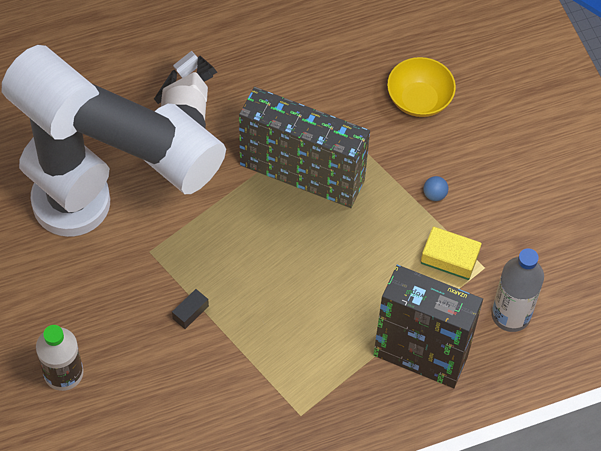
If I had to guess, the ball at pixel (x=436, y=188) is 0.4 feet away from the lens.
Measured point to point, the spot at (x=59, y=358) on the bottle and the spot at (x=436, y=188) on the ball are 2.3 feet apart.
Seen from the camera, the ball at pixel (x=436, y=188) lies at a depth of 9.2 feet.
